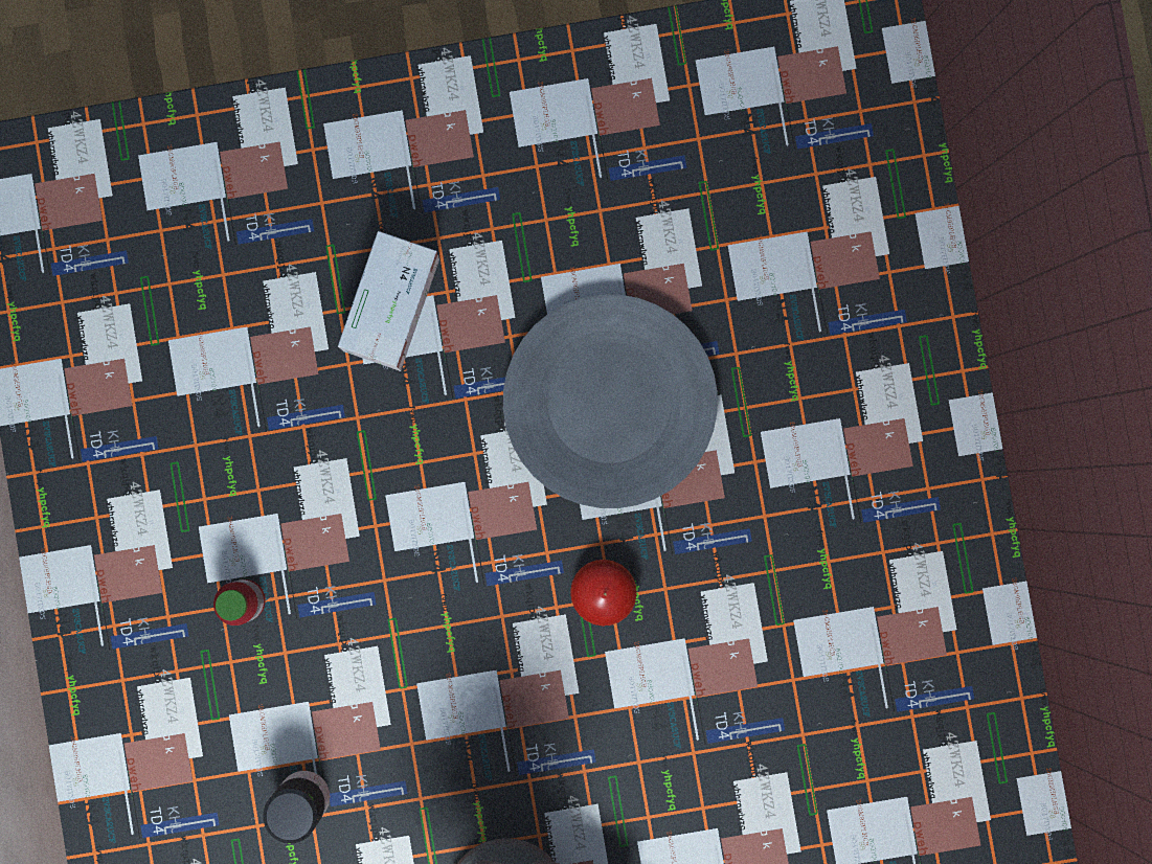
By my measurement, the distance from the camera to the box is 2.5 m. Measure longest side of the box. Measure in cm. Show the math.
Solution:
Depth: about 250.0 cm (your figure)
Edge pixels: (369, 359), (409, 241)
Span in pixels = sqrt((409 - 369)^2 + (359 - 241)^2) = 125 px
Focal length: about 1970 px
True span = depth * span in pixels / focal length = 250.0 * 125 / 1970 = 15.9 cm
